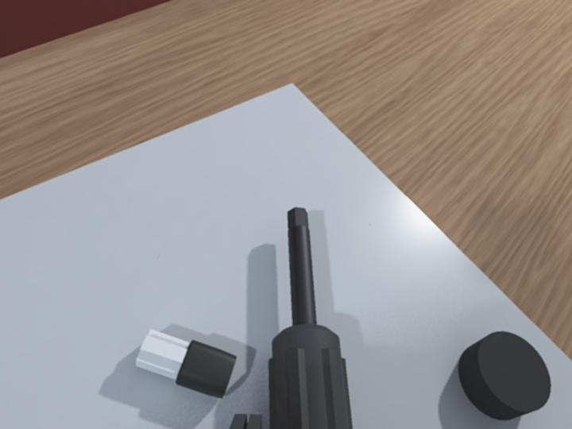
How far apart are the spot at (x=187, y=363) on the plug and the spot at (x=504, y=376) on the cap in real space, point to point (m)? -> 0.123 m.
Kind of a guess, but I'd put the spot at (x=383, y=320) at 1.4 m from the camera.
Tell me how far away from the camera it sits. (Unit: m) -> 0.211 m.
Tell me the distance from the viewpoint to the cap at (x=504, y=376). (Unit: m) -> 0.194 m.
